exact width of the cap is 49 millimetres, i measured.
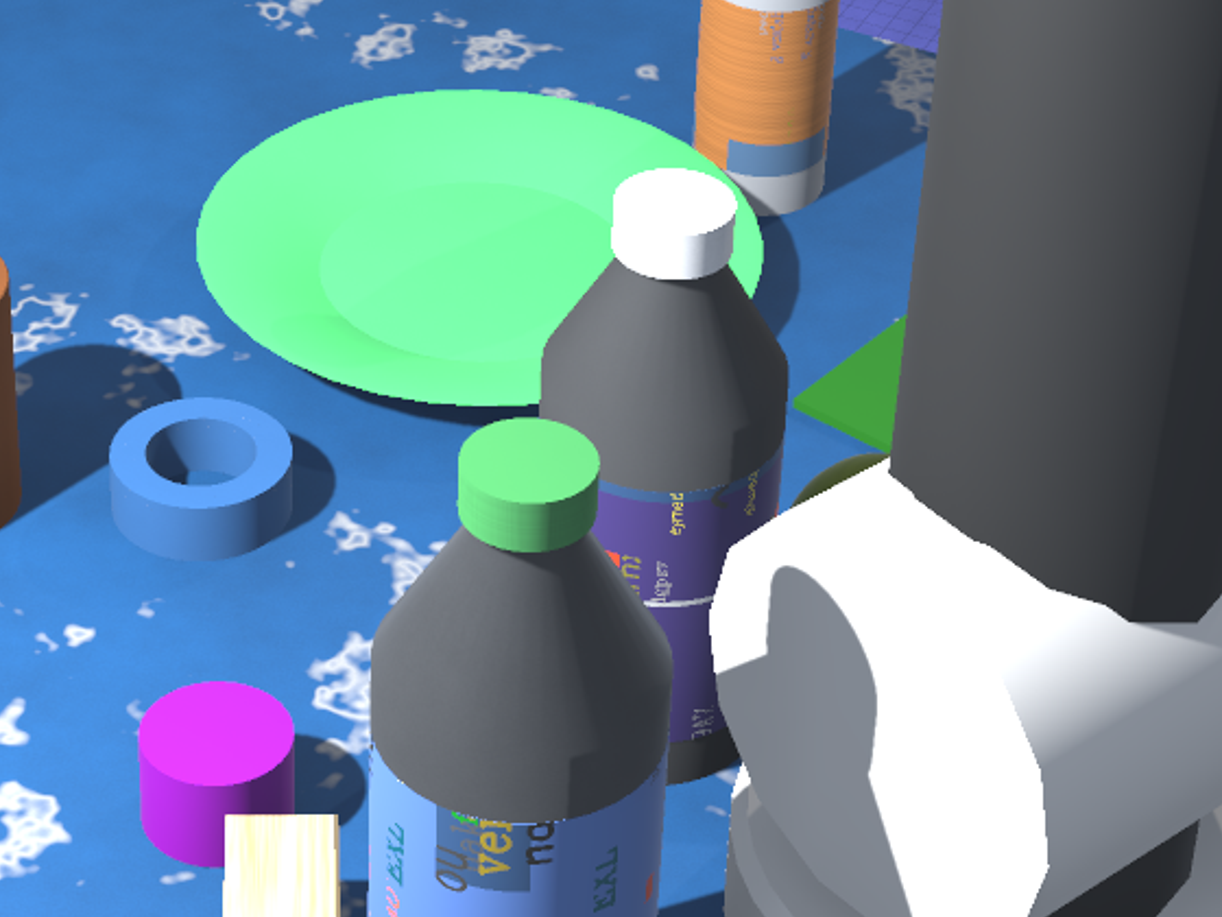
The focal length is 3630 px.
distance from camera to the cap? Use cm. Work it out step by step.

Real span ≈ 4.9 cm (as stated)
Edges: (140, 773), (293, 773)
Span in the image = 293 − 140 = 153 px
Depth = focal length × real span / span in the image = 3630 × 4.9 / 153 = 116.3 cm
